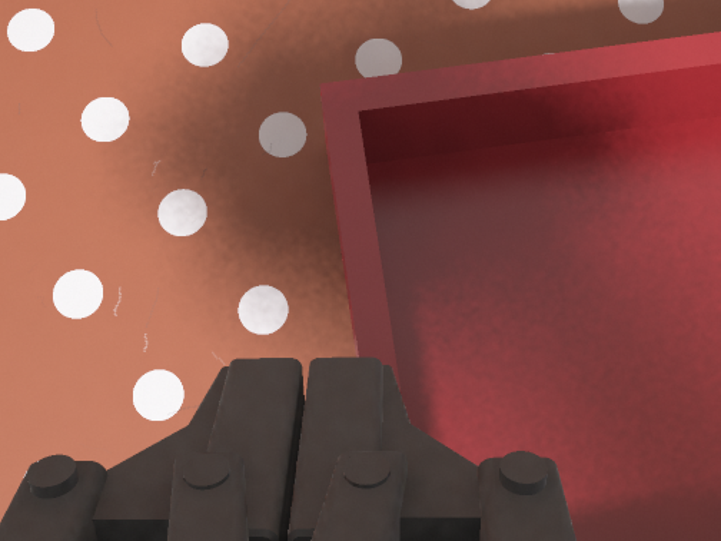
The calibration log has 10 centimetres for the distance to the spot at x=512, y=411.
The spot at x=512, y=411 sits 10 centimetres from the camera.
